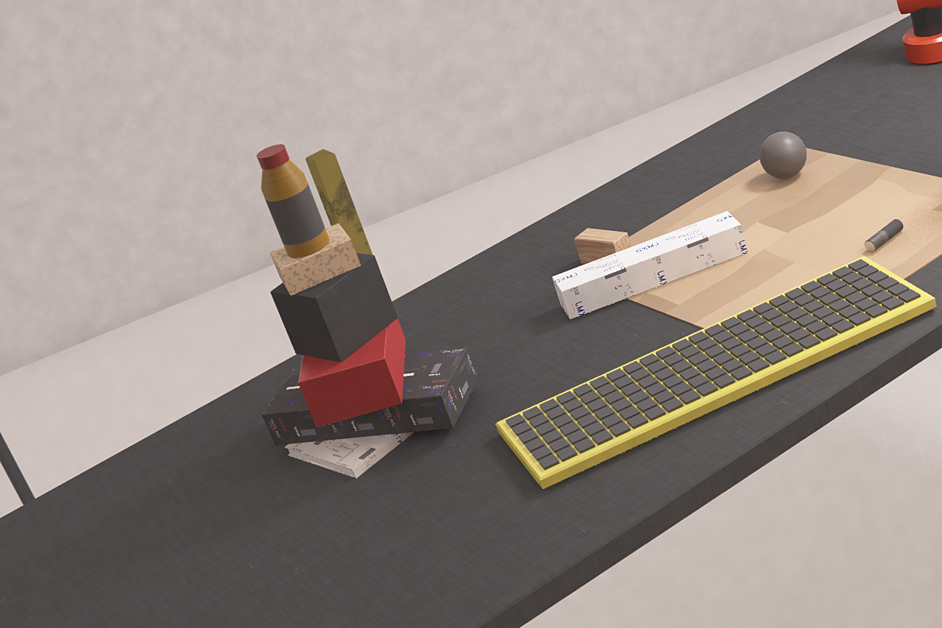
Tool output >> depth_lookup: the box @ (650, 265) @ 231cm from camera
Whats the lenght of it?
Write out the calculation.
Depth ~ 231.0 cm (as stated)
Opposite edges: (558, 299), (742, 230)
Size in pixels = sqrt((742 - 558)**2 + (299 - 230)**2) = 197 px
Focal length ~ 1550 px
Real size = depth * size in pixels / focal length = 231.0 * 197 / 1550 = 29.4 cm
